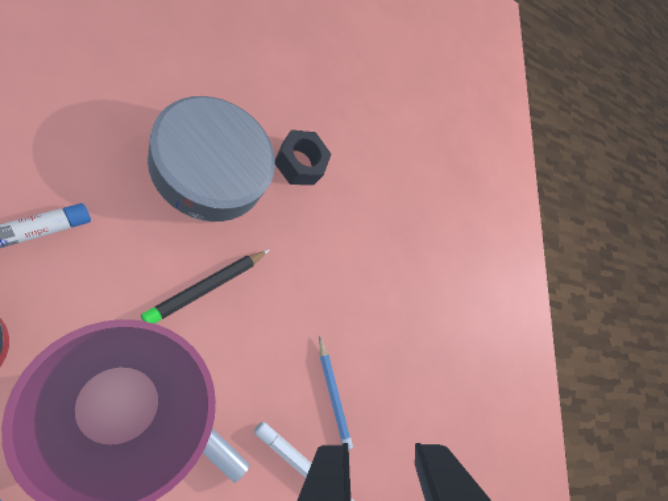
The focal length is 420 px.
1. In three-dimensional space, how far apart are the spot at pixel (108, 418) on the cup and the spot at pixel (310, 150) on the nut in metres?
Approximately 0.246 m.
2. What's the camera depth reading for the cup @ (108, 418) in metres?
Close to 0.248 m.
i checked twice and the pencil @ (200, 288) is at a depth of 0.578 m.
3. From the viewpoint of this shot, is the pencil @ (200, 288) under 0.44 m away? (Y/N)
N
